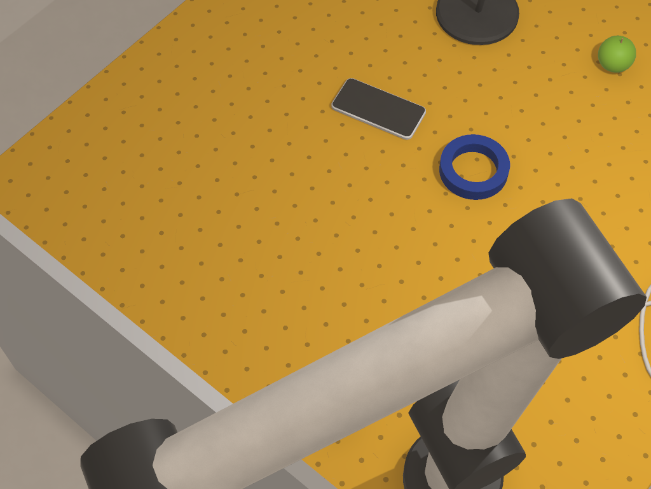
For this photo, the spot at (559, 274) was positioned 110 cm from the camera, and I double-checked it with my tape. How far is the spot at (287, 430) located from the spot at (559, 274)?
Roughly 34.8 cm.
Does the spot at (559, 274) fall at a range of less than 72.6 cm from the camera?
No.
